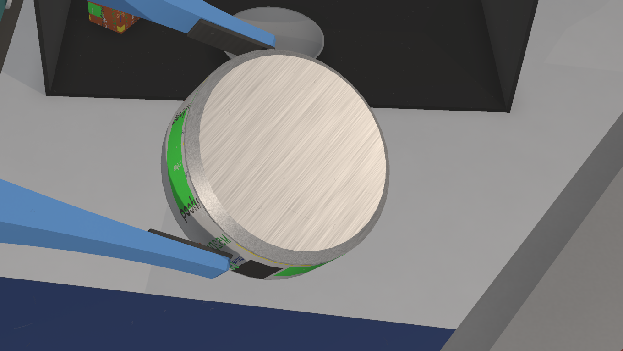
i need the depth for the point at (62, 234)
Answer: 0.371 m
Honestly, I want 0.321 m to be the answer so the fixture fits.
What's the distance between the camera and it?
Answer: 0.371 m
